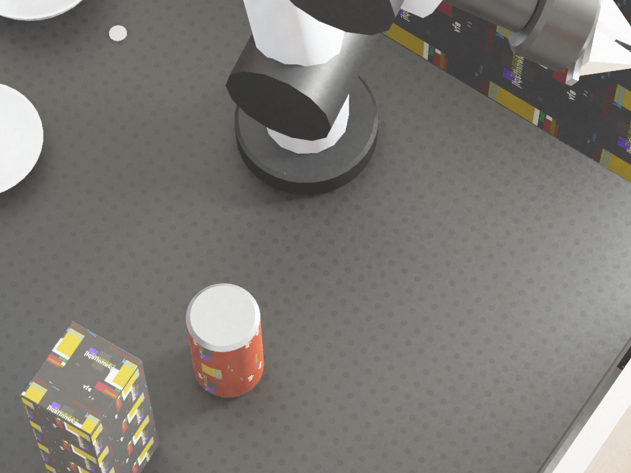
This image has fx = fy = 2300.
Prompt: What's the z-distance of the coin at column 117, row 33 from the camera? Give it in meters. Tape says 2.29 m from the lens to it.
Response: The answer is 2.29 m.

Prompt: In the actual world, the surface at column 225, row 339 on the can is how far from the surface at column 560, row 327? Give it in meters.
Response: 0.34 m

